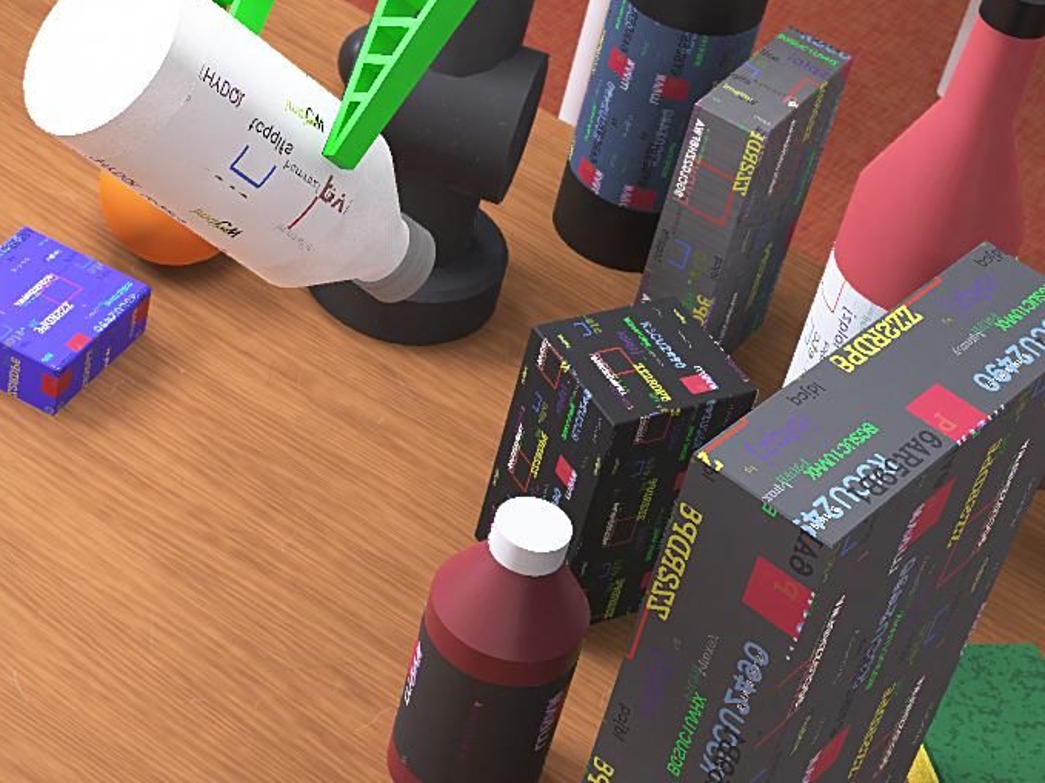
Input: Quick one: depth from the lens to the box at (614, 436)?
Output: 110.2 cm
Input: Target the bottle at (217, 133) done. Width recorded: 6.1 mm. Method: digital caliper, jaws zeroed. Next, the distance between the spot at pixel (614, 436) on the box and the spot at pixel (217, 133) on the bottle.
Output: 32.6 cm
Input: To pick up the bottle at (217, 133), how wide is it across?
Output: That 6.1 mm doesn't fit this picture. I'd estimate 6.1 cm.
